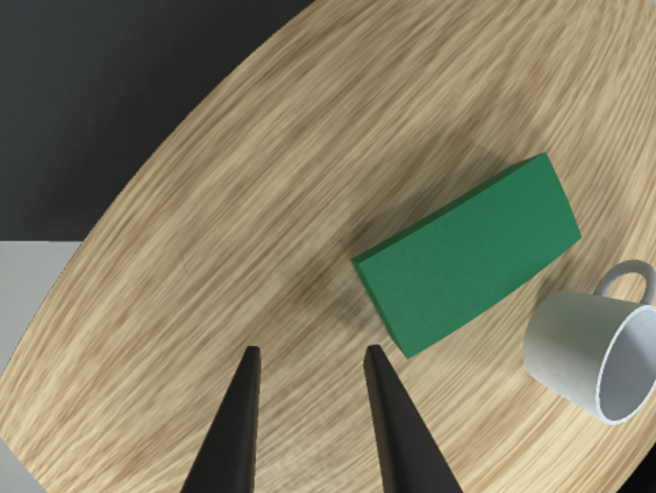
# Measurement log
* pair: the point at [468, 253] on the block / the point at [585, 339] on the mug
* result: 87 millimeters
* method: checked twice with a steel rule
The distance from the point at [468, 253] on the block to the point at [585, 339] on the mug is 87 millimeters.
